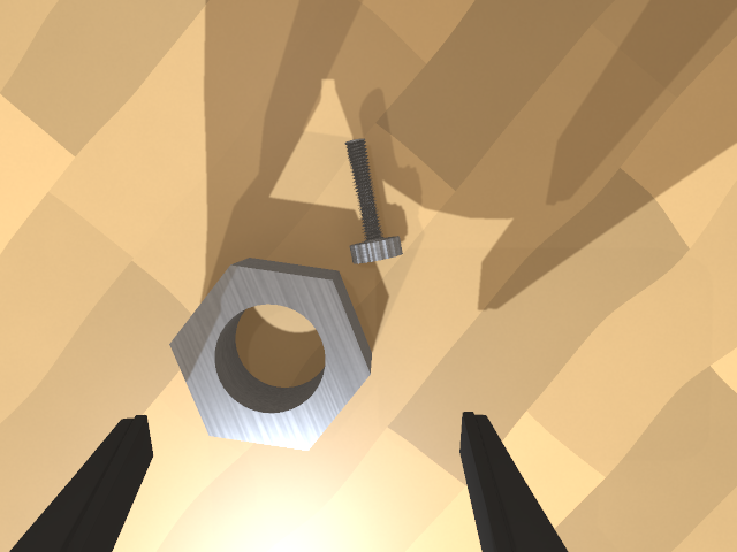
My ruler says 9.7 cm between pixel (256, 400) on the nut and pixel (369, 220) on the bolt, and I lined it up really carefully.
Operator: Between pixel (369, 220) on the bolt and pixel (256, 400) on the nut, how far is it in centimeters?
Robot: 9.7cm
